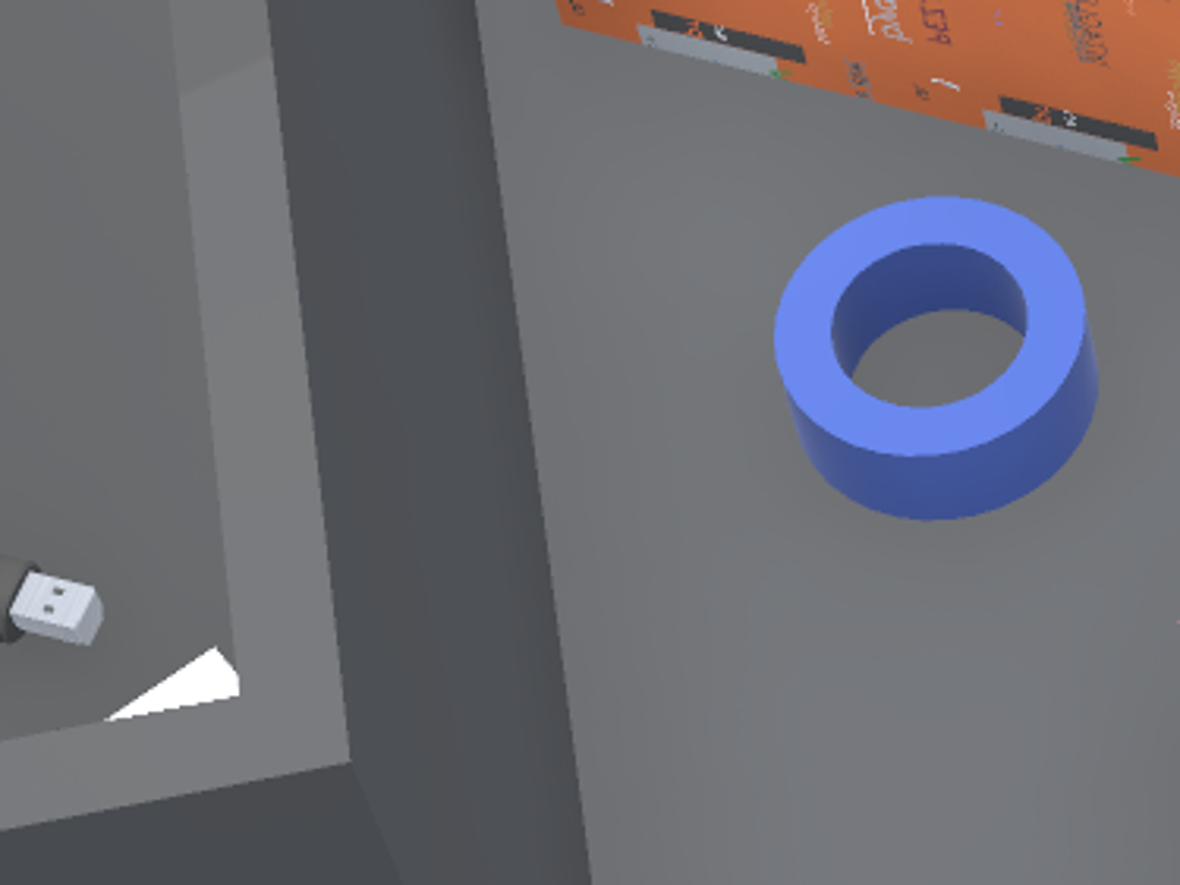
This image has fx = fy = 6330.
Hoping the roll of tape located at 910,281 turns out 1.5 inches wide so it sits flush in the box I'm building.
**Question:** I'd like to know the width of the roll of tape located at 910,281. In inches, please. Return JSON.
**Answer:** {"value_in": 1.9}

